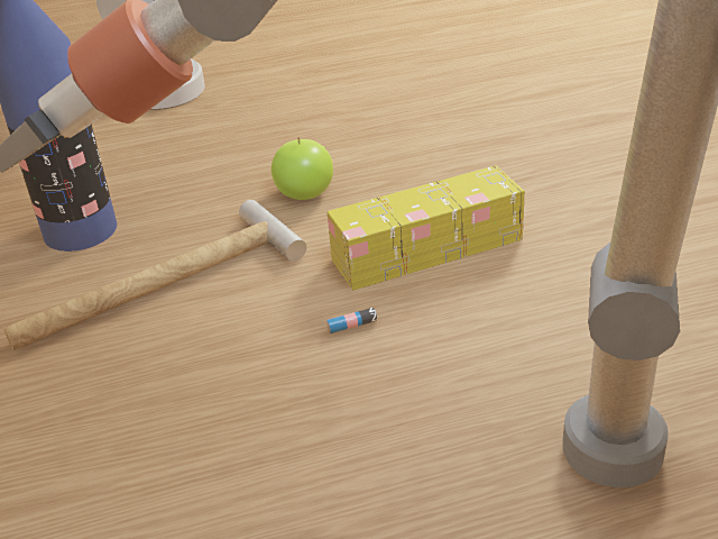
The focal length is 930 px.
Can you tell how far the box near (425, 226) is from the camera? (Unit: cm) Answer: 98.4 cm
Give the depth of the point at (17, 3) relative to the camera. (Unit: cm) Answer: 94.7 cm
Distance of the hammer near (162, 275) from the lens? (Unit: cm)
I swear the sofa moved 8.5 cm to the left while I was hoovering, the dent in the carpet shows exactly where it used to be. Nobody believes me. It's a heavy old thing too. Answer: 100.4 cm
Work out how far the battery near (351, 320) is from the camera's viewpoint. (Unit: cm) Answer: 93.5 cm
